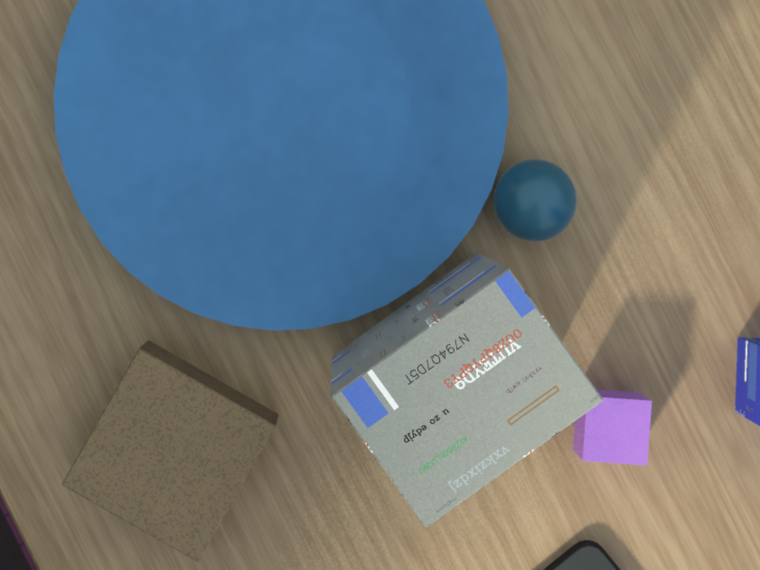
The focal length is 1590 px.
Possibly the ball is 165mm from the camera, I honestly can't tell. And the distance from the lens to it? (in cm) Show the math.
Physical size ≈ 4.2 cm
Endpoints: (493, 200), (576, 200)
Apparent size = 576 − 493 = 83 px
Distance from the camera = focal length × physical size ÷ apparent size = 1590 × 4.2 ÷ 83 = 80.5 cm
